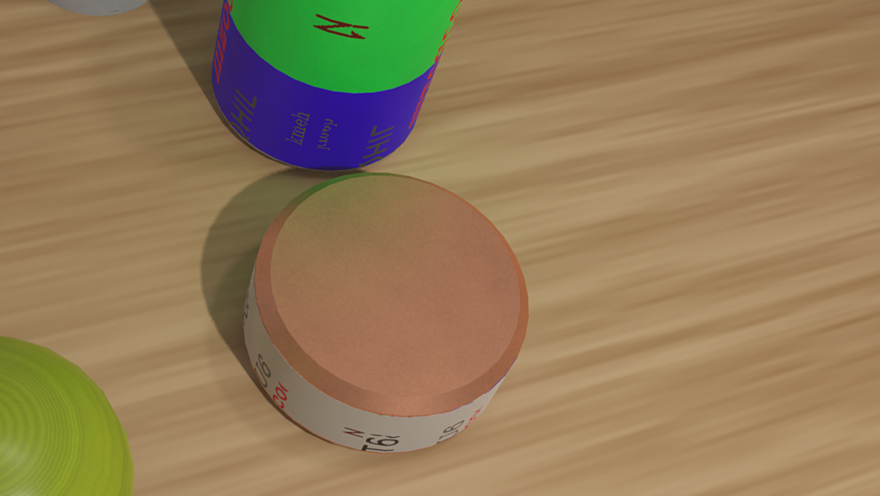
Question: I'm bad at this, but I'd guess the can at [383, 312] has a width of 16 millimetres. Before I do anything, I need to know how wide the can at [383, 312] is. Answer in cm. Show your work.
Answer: Depth ≈ 41.7 cm
Opposite edges: (253, 272), (517, 355)
Apparent size = √((517 − 253)² + (355 − 272)²) = 277 px
Focal length ≈ 1400 px
Physical size = depth × apparent size / focal length = 41.7 × 277 / 1400 = 8.3 cm
